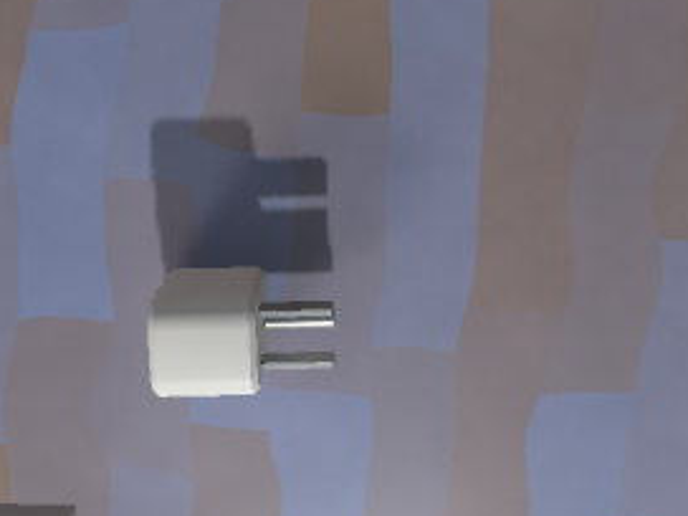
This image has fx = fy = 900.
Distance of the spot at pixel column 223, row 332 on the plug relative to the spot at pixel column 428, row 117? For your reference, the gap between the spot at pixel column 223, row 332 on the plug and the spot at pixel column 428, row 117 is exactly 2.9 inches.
2.9 inches
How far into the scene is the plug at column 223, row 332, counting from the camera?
8.3 inches
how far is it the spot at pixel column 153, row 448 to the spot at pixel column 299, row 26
4.7 inches
